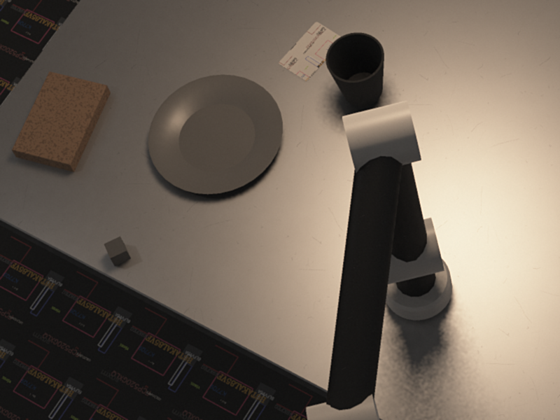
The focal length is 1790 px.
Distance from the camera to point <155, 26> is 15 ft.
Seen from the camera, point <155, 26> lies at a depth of 15 ft.
